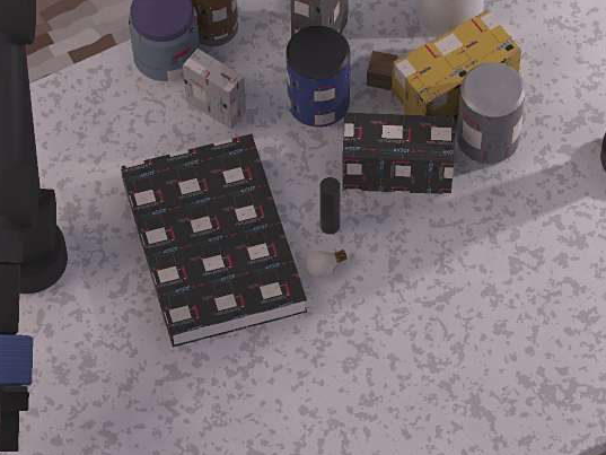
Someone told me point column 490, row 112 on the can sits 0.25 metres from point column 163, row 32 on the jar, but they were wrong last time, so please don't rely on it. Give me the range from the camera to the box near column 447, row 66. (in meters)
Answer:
2.93 metres
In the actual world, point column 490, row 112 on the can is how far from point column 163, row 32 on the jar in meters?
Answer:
0.39 metres
